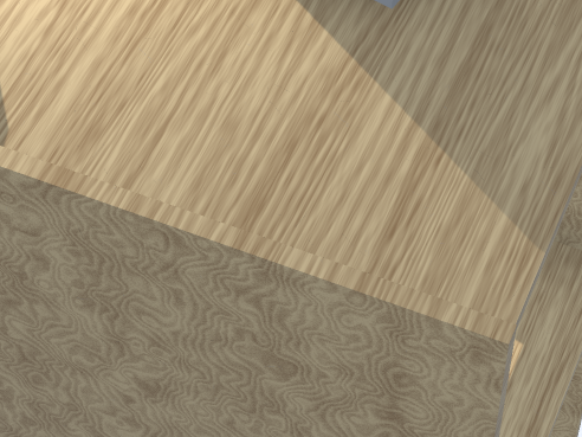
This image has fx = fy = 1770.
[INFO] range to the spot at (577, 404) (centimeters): 99.2
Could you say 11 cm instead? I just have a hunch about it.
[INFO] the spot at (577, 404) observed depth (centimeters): 99.2
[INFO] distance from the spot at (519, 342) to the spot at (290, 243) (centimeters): 31.7
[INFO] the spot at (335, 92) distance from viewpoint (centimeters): 58.7
